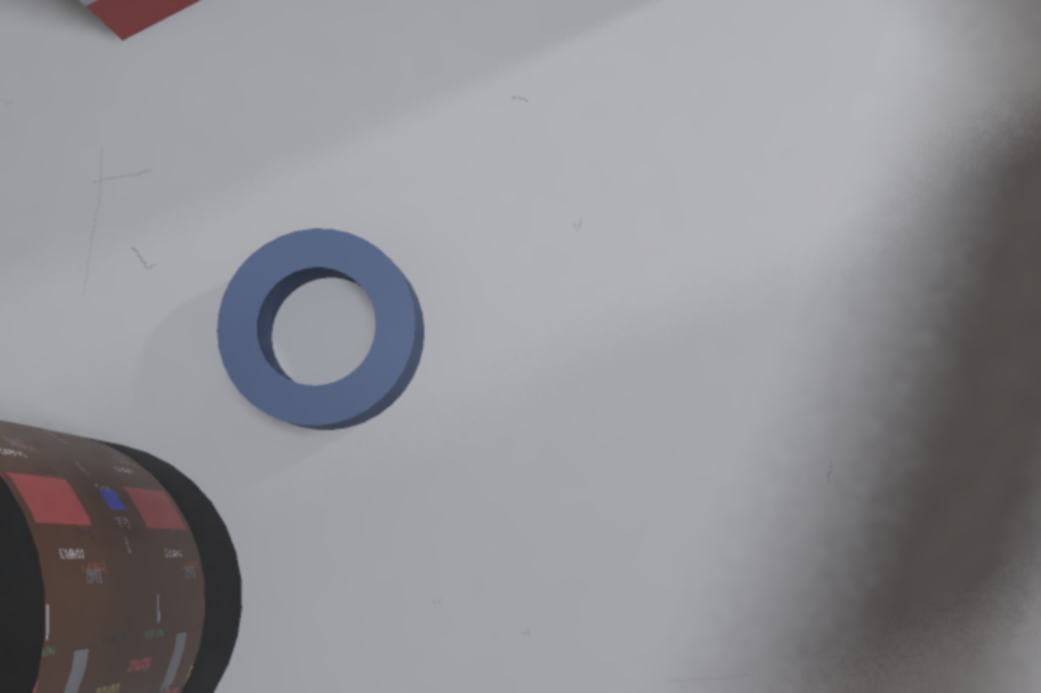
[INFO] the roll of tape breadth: 5.6 centimetres
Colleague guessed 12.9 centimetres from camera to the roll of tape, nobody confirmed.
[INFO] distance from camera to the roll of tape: 47.3 centimetres
